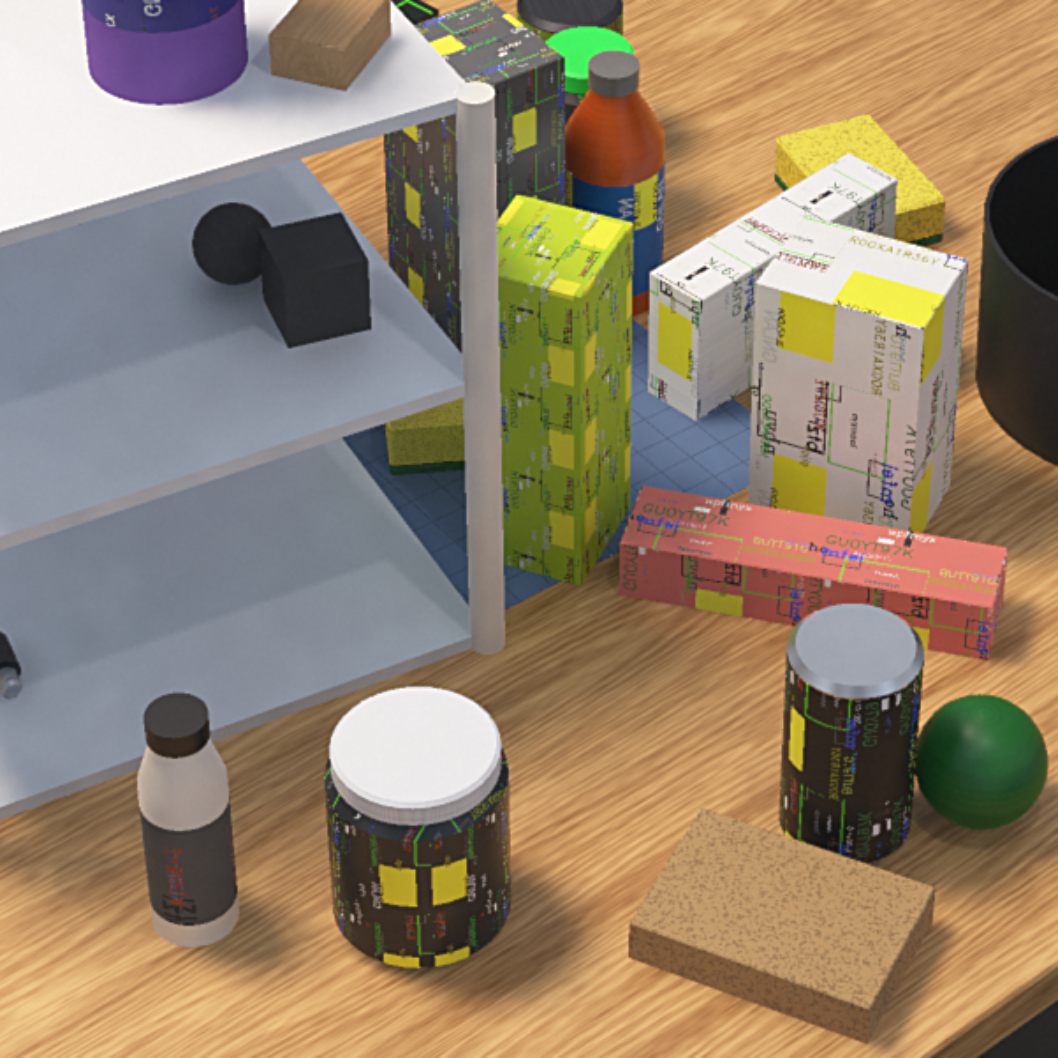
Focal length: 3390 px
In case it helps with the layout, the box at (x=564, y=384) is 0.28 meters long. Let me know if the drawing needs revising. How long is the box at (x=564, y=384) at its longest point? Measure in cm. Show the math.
Actual size ≈ 28.0 cm (your figure)
Answer: 28.0 cm
